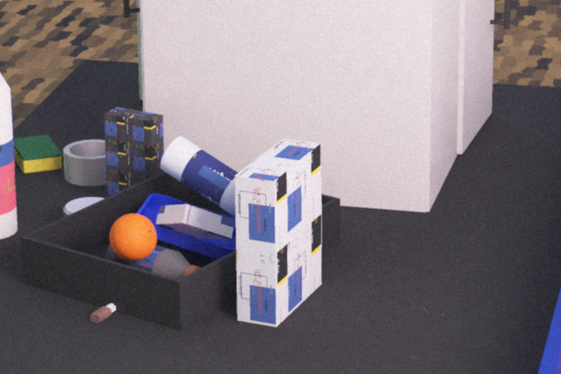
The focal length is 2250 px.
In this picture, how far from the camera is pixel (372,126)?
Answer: Around 11.8 feet
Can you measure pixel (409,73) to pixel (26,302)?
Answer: Around 2.3 feet
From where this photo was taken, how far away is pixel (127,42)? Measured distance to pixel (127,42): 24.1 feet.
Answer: 24.1 feet
